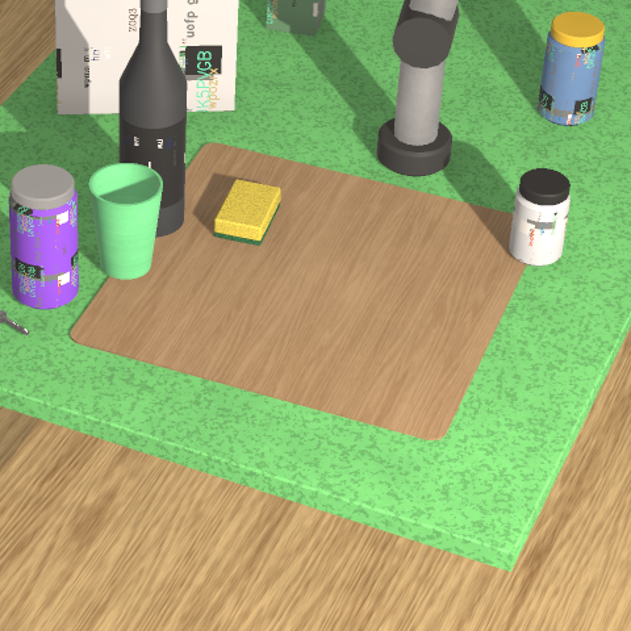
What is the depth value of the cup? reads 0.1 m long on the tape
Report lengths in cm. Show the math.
True size ≈ 10.0 cm (as stated)
Opposite edges: (126, 163), (126, 279)
Size in pixels = 279 - 163 = 116 px
Focal length ≈ 2220 px
Distance from the camera = focal length · true size / size in pixels = 2220 · 10.0 / 116 = 191.4 cm
